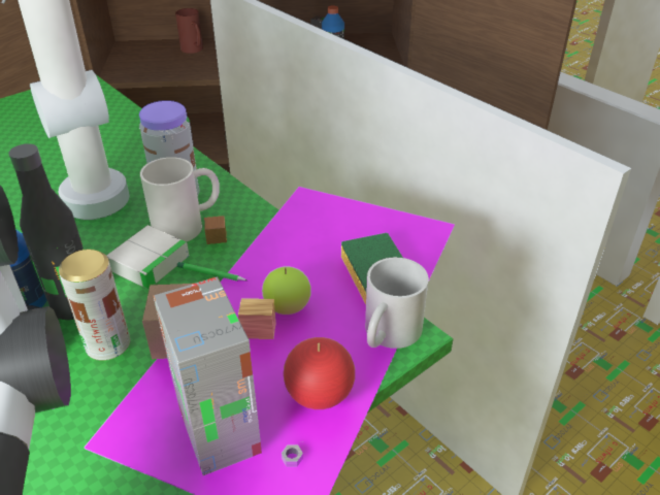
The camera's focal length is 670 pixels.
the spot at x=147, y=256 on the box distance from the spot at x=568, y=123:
54.5 inches
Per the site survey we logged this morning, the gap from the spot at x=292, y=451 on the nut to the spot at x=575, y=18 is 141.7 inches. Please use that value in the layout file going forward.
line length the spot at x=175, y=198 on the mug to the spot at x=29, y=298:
8.9 inches
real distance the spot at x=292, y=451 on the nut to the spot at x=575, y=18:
141.7 inches
